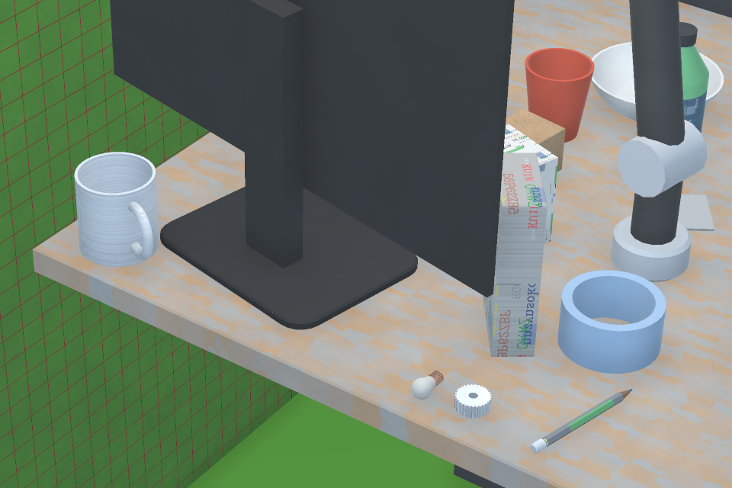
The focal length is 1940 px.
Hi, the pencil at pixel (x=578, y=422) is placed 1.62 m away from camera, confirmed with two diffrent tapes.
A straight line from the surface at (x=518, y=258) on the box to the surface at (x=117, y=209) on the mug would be 0.38 m long.
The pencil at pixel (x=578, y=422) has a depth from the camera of 1.62 m.
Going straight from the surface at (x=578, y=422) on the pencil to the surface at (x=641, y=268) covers 0.23 m.
